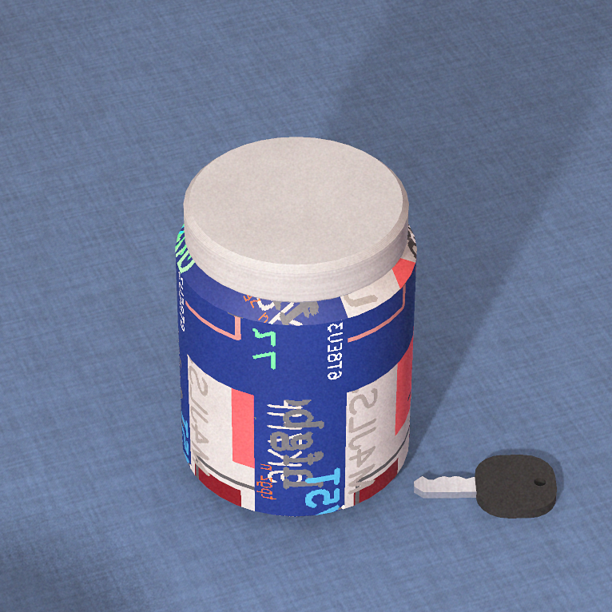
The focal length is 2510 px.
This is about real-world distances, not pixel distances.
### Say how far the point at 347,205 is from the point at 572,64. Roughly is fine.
approx. 28 cm

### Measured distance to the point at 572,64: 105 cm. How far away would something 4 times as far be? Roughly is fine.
420 cm

